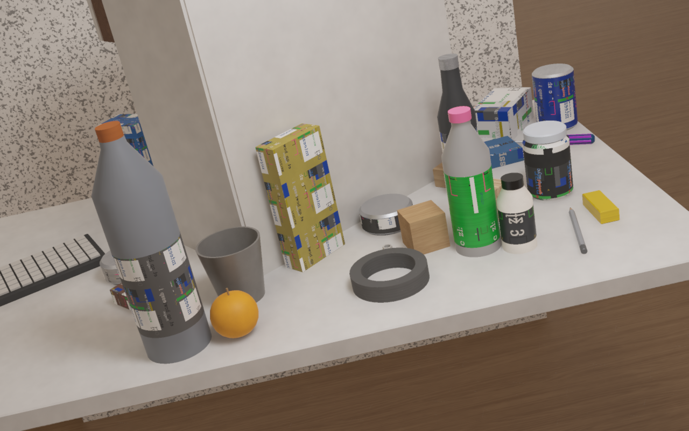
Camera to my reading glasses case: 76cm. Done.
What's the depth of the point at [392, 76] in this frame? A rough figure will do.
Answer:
132cm
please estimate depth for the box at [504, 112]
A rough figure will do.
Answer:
150cm
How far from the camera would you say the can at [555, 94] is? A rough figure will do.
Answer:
149cm
